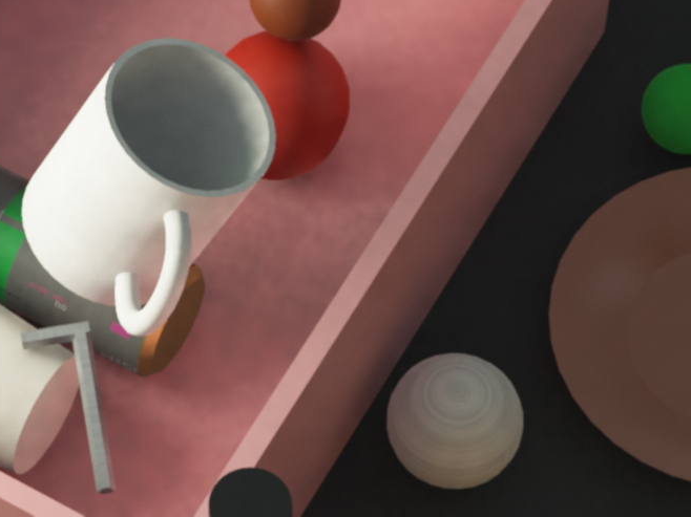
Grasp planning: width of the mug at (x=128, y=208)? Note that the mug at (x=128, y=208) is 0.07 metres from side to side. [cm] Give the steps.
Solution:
True span = 7.0 cm (as stated)
No estimate is needed, so the answer is 7.0 cm.
